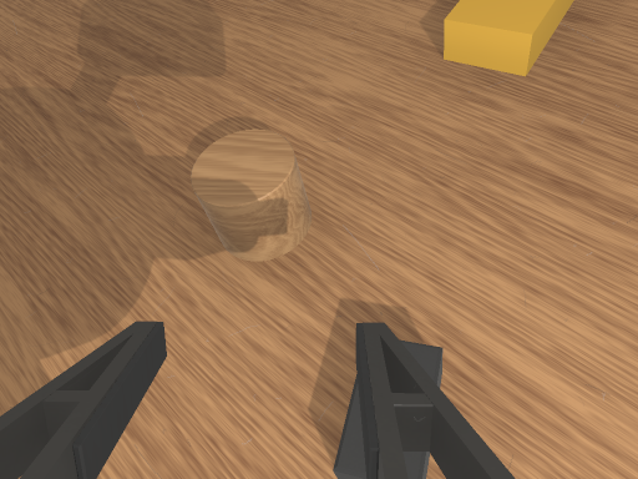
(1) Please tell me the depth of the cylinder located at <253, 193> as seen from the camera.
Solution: 0.231 m
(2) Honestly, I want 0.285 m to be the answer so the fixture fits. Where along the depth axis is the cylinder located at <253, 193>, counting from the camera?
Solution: 0.231 m
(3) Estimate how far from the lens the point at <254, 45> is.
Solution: 0.384 m
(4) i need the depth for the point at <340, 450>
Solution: 0.174 m
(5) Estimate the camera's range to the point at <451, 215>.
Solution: 0.259 m
